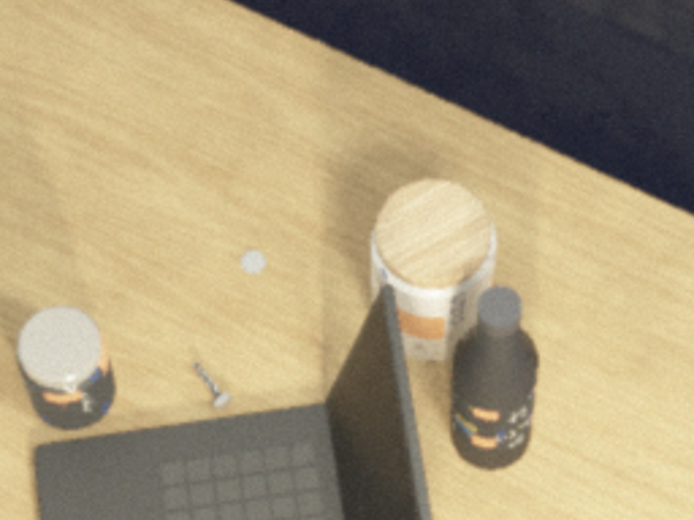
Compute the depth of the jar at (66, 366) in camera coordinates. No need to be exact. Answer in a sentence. The jar at (66, 366) is at a depth of 1.9 m.
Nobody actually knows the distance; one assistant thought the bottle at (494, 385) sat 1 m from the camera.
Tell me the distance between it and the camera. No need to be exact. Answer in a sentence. Relative to the camera, the bottle at (494, 385) sits at a depth of 1.9 m.
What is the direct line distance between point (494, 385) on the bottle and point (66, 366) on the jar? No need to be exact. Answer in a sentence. As the crow flies, point (494, 385) on the bottle to point (66, 366) on the jar is 0.3 m.
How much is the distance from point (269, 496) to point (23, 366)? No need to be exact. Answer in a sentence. The direct distance between point (269, 496) and point (23, 366) works out to 0.2 m.
